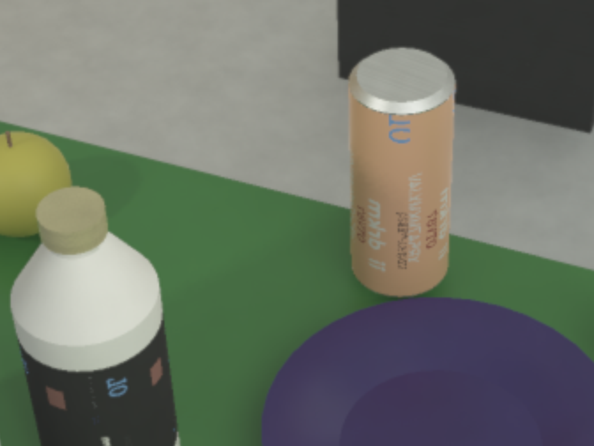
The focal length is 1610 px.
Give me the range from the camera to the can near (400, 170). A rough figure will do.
82 cm

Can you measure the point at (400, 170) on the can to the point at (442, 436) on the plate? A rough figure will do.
13 cm

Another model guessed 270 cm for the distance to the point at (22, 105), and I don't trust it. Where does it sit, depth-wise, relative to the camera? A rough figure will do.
256 cm

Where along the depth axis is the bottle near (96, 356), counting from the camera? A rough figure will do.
71 cm

